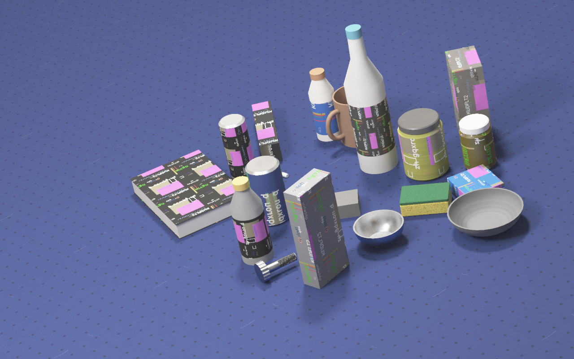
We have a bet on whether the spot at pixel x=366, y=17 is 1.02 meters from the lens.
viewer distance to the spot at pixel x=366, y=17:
3.98 meters
